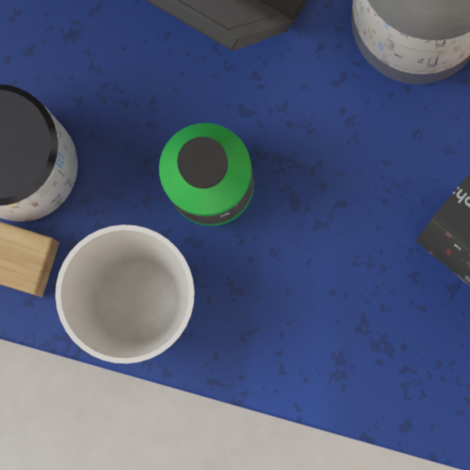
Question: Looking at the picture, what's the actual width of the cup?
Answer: about 8.3 cm

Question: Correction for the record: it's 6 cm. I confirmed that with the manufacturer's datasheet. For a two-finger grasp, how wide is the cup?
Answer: 6 cm

